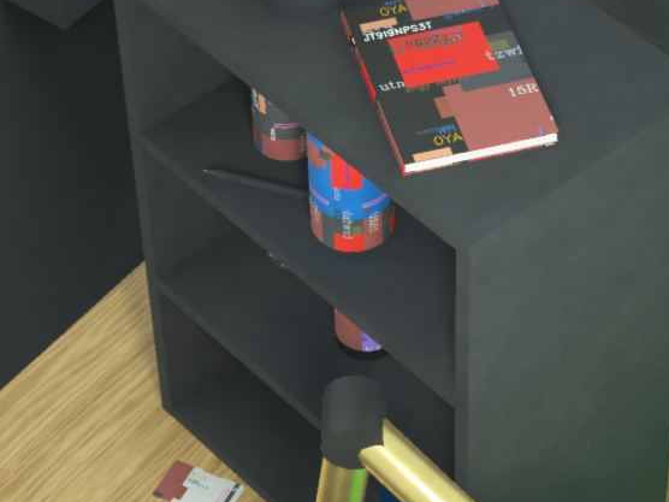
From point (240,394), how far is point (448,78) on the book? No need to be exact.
70 centimetres.
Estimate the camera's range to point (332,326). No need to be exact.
275 centimetres.
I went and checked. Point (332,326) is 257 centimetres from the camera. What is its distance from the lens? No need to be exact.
257 centimetres.
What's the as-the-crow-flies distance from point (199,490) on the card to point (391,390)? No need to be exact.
29 centimetres.
